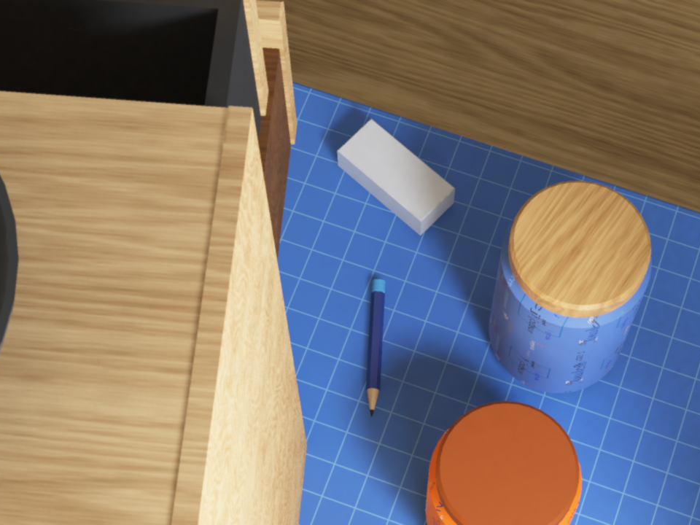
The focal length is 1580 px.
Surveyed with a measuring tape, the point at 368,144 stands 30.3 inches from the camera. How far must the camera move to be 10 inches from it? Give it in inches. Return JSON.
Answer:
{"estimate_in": 20.3}
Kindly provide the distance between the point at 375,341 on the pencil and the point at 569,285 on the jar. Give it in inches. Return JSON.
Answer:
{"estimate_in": 5.1}
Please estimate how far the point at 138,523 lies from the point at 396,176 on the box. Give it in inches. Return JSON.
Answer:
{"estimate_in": 15.6}
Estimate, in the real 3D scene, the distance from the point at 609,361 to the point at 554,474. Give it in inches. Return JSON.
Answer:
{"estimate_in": 3.5}
